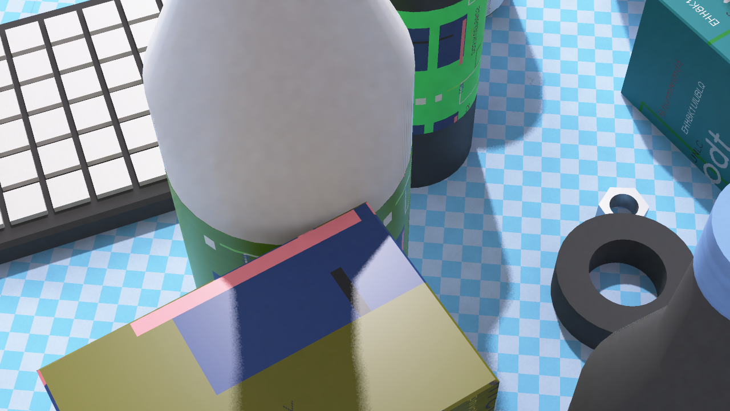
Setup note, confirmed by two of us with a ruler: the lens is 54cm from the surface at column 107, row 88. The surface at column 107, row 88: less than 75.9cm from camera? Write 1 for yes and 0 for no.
1

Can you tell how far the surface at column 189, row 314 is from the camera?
30.6cm

